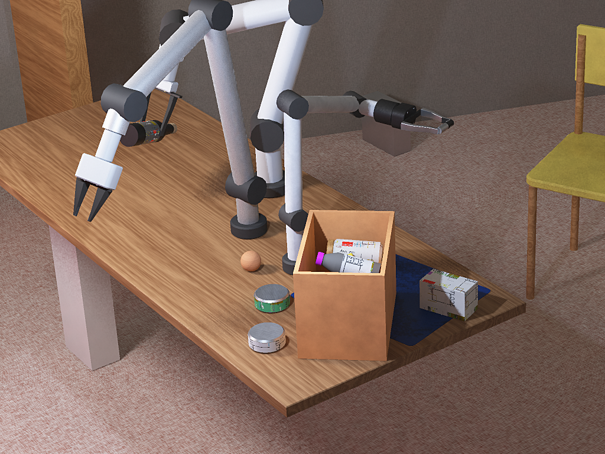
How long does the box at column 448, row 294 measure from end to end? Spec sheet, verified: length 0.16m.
0.16m end to end.

